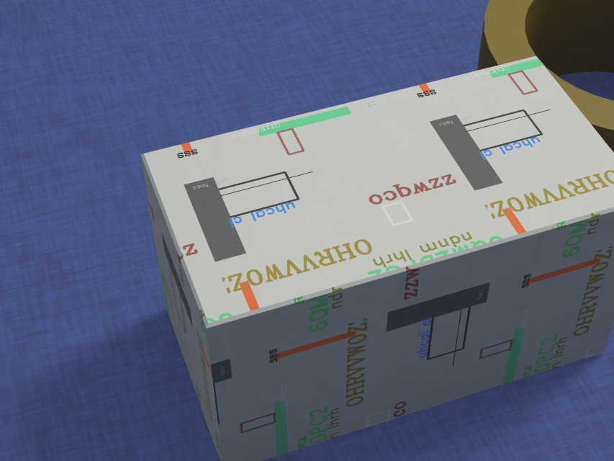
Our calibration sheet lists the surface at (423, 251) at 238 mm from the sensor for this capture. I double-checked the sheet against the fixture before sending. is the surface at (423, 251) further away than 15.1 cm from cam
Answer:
yes
